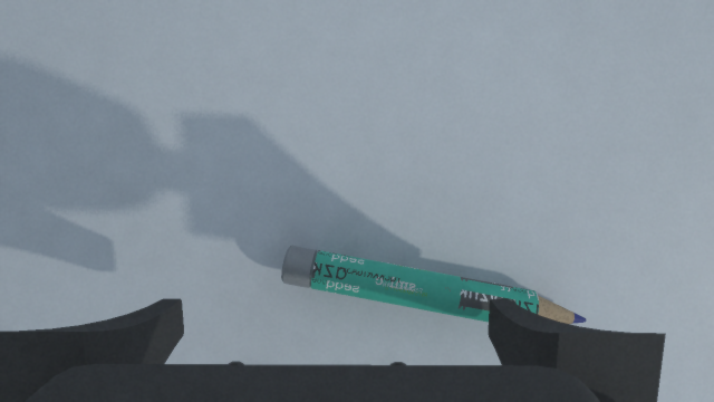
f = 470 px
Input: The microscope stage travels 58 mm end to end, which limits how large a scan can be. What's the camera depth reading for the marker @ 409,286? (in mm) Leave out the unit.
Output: 165
